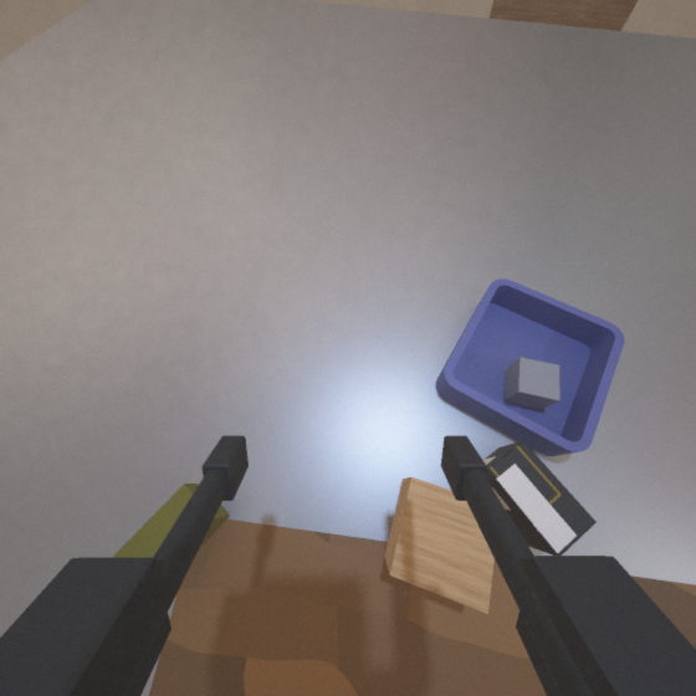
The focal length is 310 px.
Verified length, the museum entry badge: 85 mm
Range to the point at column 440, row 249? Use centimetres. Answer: ~35 cm
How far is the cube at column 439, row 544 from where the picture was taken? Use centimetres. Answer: ~18.5 cm
